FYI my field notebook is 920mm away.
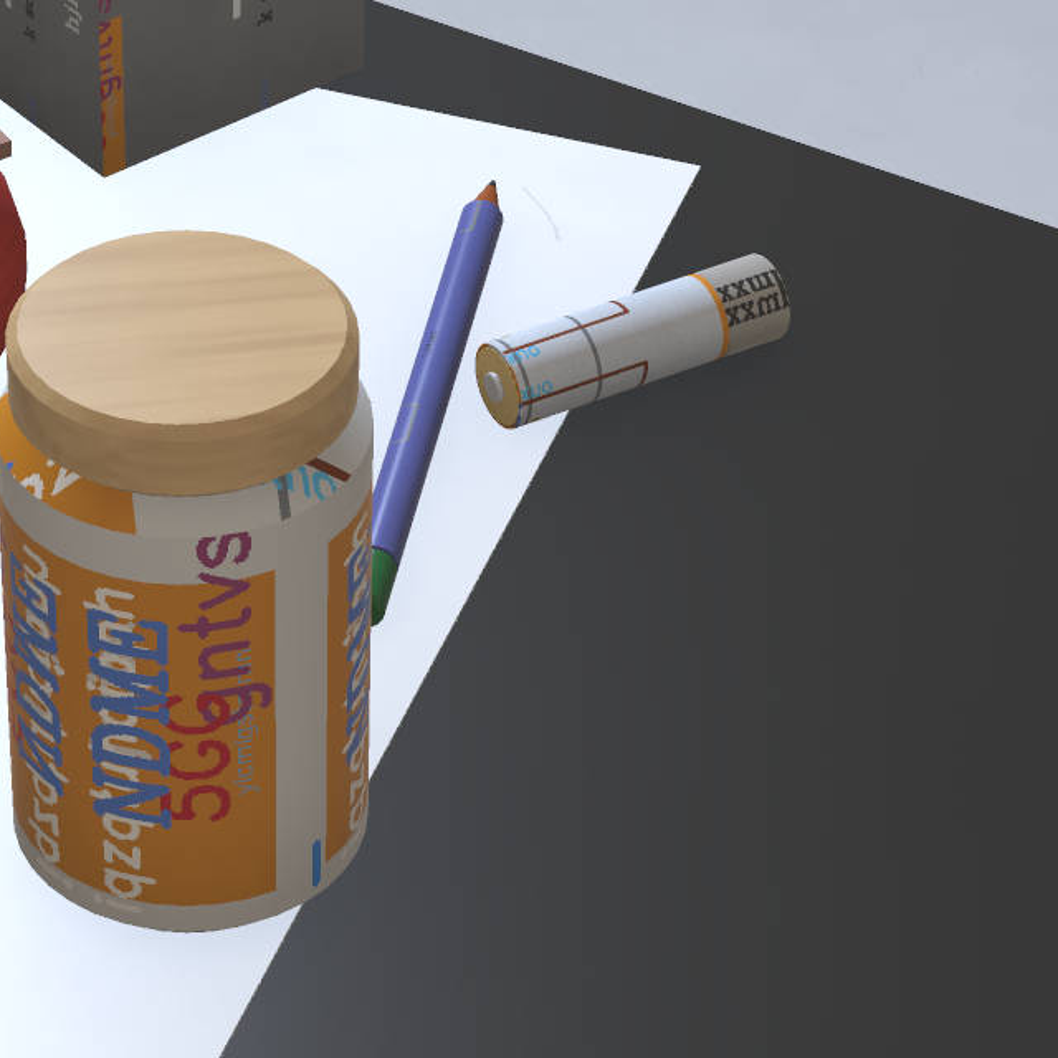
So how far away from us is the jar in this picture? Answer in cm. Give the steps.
Real span ≈ 12.4 cm
Endpoints: (183, 230), (183, 931)
Span in the image = 931 − 230 = 701 px
Focal length ≈ 4700 px
Depth = focal length × real span / span in the image = 4700 × 12.4 / 701 = 83.1 cm
